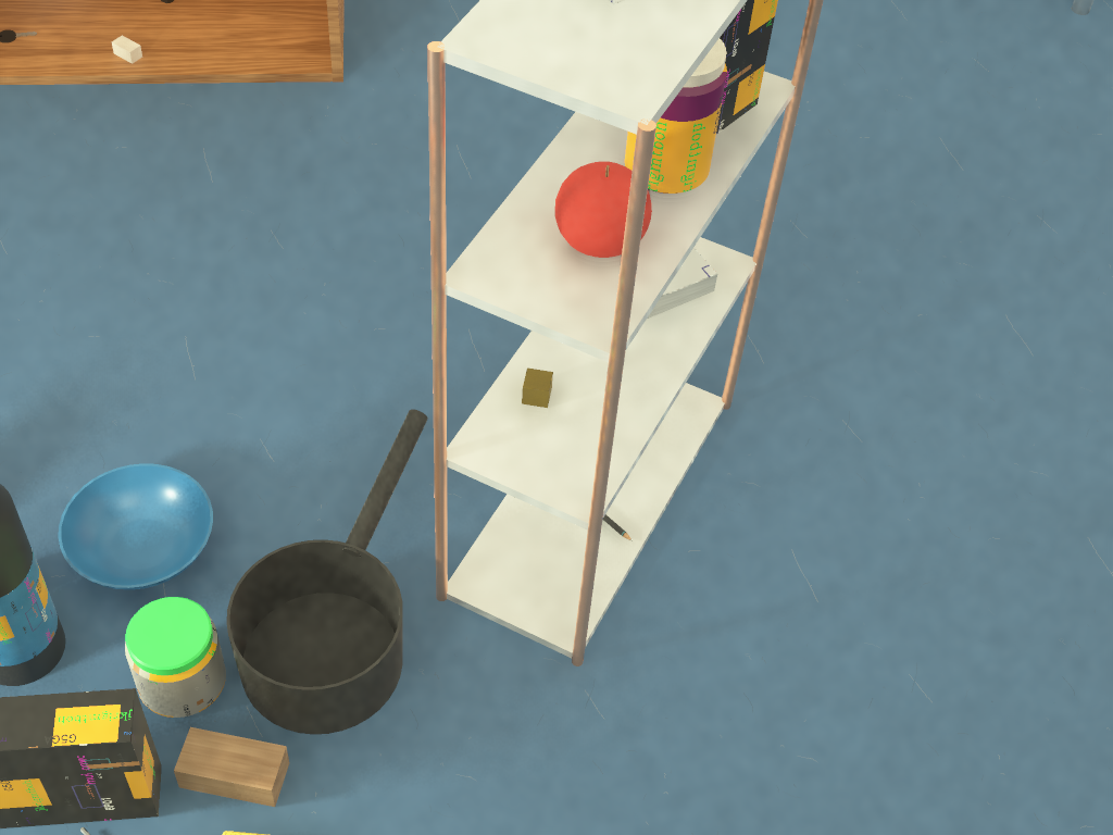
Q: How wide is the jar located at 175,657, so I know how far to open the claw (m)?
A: roughly 0.08 m
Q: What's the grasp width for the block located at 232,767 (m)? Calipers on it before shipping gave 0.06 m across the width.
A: 0.06 m
